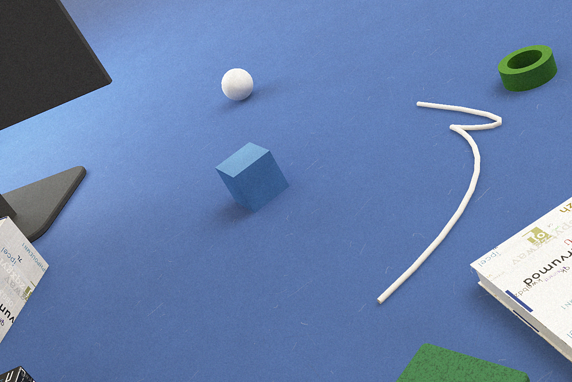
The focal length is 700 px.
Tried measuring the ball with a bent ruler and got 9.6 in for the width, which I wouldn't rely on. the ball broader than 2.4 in No
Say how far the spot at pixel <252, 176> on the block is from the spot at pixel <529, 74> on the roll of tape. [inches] Just about 10.6 in.
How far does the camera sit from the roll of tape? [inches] Approximately 24.9 in.
